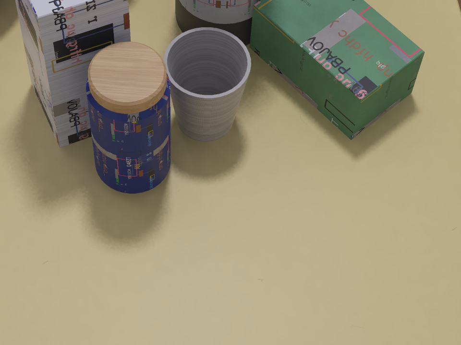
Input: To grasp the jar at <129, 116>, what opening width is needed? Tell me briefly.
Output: 0.064 m or so.
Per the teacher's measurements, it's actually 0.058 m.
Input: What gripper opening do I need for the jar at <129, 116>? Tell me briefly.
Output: 0.058 m wide.
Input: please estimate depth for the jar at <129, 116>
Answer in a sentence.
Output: The depth is 0.775 m.
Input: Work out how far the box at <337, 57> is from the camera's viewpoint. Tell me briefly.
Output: Depth: 0.873 m.
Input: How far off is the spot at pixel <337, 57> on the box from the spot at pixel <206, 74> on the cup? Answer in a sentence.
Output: I get 0.107 m.
